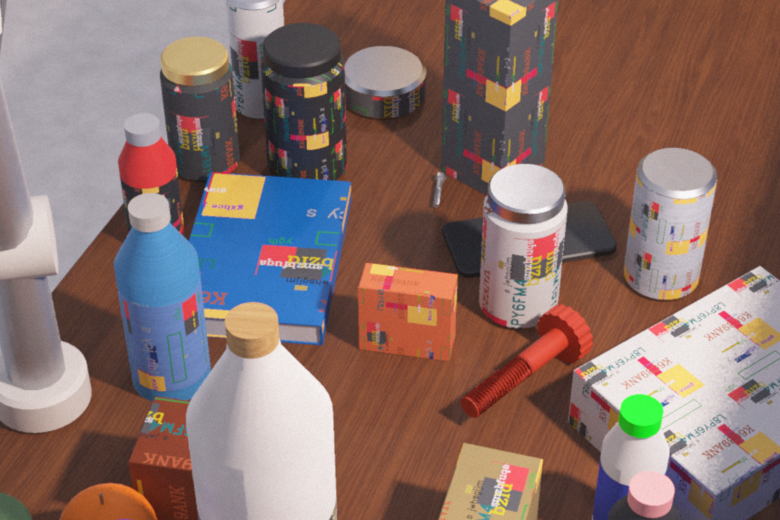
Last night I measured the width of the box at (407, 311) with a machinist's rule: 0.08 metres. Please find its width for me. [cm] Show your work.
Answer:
True size = 8.0 cm (as stated)
Answer: 8.0 cm
